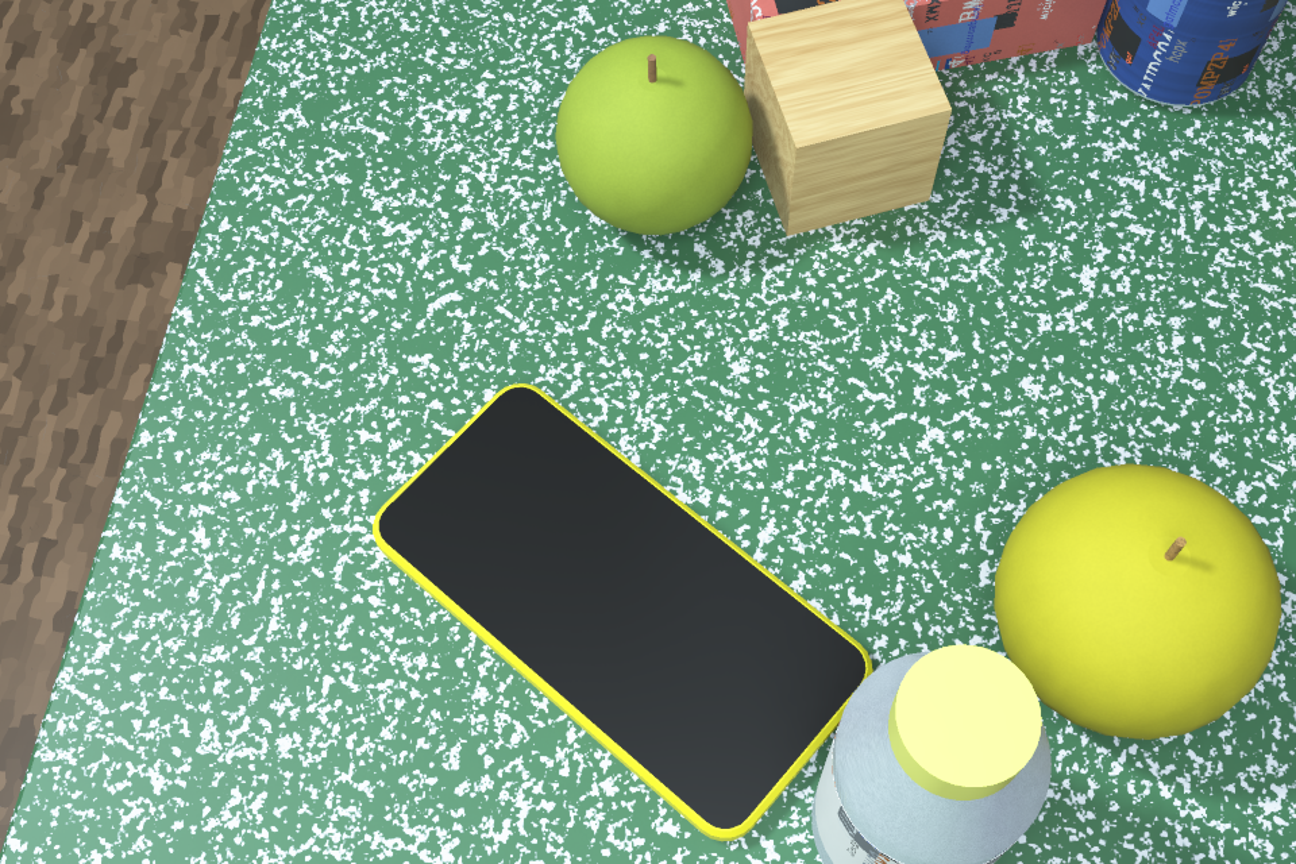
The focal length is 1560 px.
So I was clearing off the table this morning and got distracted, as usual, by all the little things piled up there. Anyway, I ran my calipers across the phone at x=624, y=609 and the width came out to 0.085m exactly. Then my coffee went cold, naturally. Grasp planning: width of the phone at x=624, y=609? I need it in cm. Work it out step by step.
True span = 8.5 cm, as given
Answer: 8.5 cm
